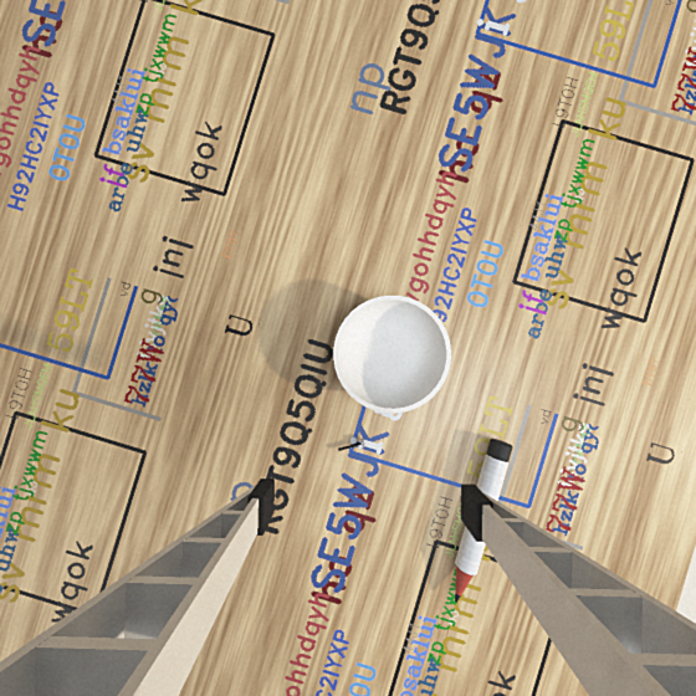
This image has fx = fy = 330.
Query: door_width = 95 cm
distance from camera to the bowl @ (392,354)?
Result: The depth of the bowl @ (392,354) is 25 cm.
